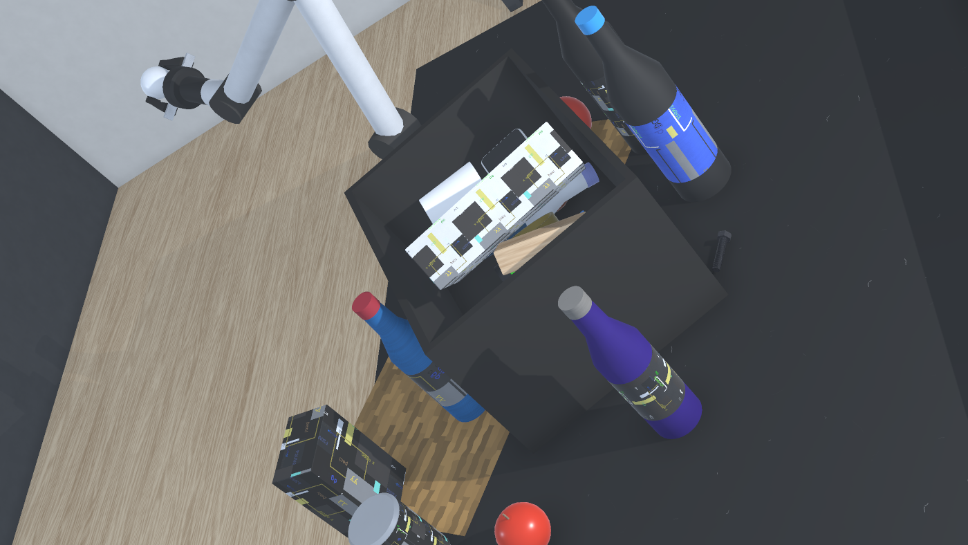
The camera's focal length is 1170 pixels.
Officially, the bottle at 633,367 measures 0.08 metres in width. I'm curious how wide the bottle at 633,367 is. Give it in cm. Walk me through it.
Physical size = 8.0 cm (your figure)
There's nothing to calculate: the width is 8.0 cm.
